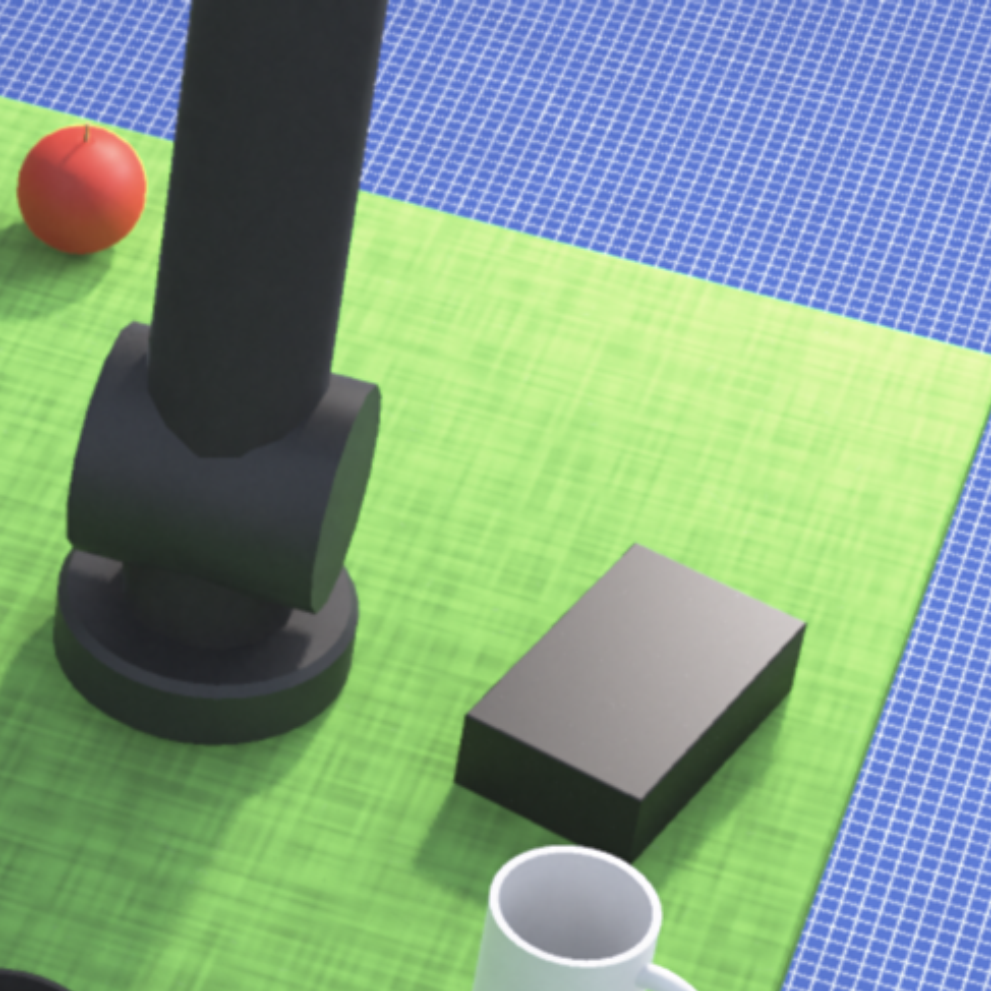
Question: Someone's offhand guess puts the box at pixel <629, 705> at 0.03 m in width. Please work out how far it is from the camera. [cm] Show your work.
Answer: Real size ~ 9.5 cm
Opposite edges: (550, 628), (711, 777)
Size in pixels = sqrt((711 - 550)**2 + (777 - 628)**2) = 219 px
Focal length ~ 5180 px
Depth = focal length * real size / size in pixels = 5180 * 9.5 / 219 = 224.7 cm
